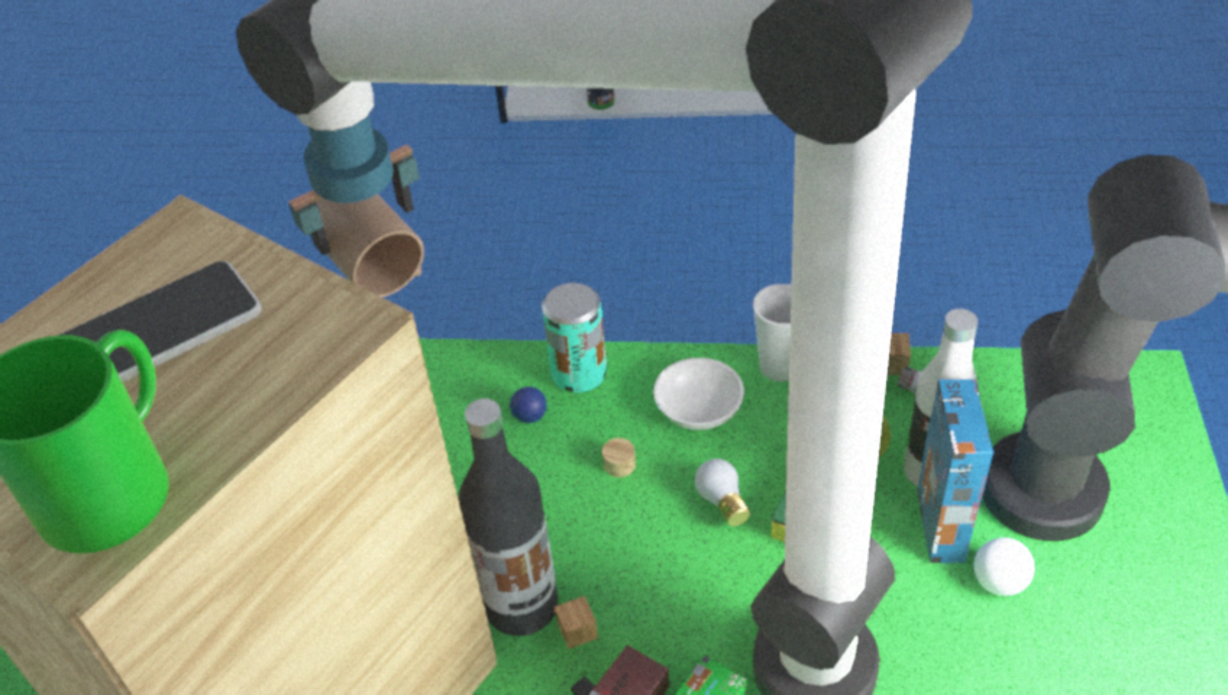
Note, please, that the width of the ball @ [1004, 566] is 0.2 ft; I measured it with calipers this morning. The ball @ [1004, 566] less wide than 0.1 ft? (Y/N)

N.

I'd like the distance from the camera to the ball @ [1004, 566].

4.5 ft.

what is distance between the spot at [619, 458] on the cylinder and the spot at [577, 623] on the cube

0.8 ft.

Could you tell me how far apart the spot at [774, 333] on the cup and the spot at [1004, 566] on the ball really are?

1.3 ft.

